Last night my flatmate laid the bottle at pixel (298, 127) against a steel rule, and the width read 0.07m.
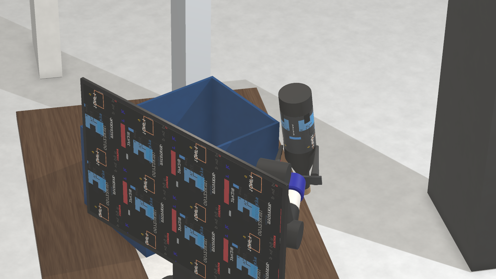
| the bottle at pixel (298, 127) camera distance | 3.02m. |
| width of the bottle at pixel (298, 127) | 0.07m. |
